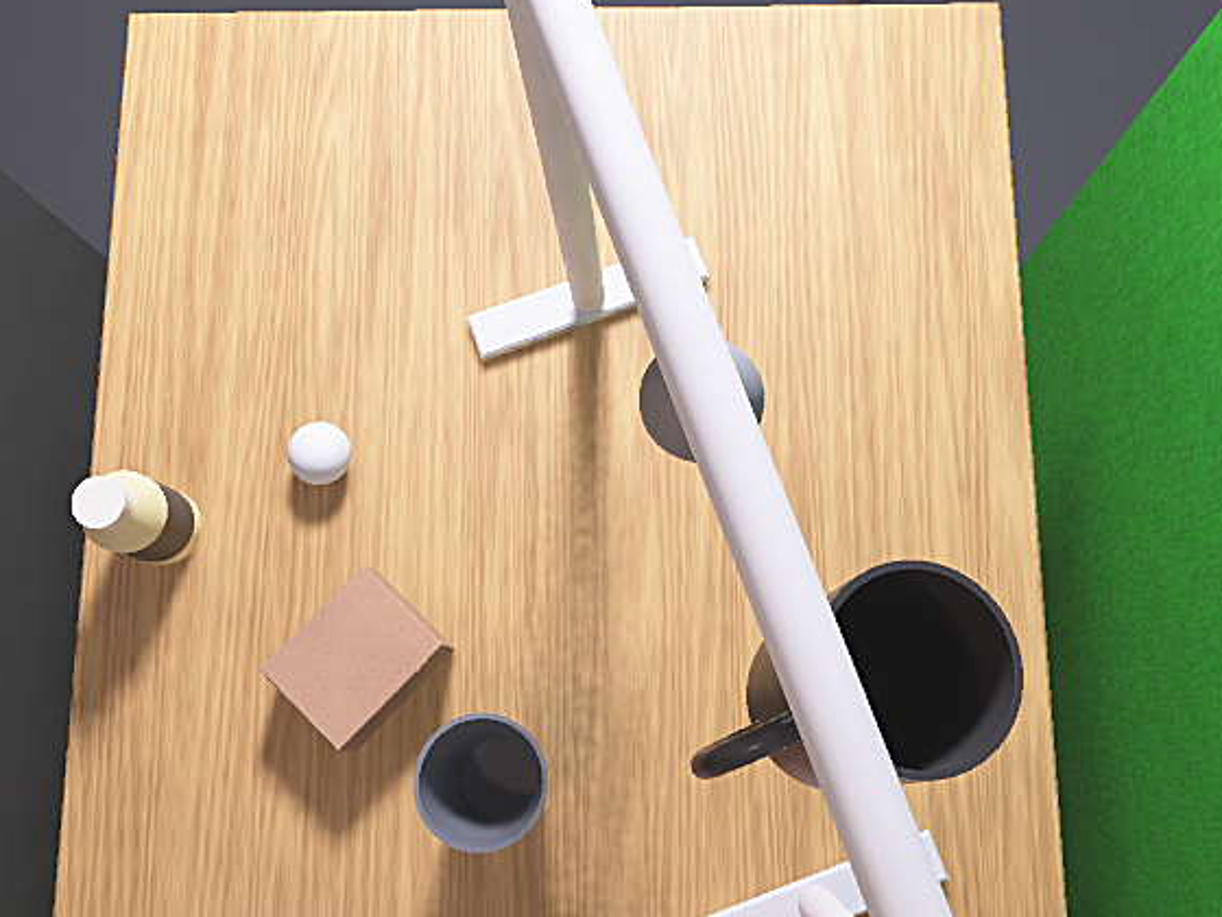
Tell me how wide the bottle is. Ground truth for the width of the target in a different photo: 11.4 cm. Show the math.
Depth ≈ 82.1 cm
Edge pixels: (124, 553), (149, 478)
Size in pixels = √((149 − 124)² + (553 − 478)²) = 79 px
Focal length ≈ 1390 px
Real size = depth × size in pixels ÷ focal length = 82.1 × 79 ÷ 1390 = 4.7 cm
